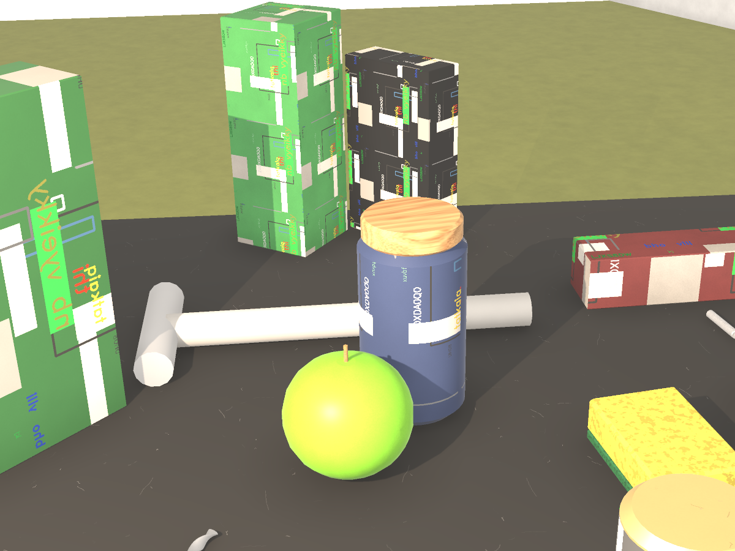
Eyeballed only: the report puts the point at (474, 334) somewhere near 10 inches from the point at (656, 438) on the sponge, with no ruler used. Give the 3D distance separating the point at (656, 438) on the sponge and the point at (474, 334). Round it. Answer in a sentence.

Between the point at (656, 438) on the sponge and the point at (474, 334), the distance is 8 inches.

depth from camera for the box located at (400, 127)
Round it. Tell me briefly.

The box located at (400, 127) sits 35 inches from the camera.

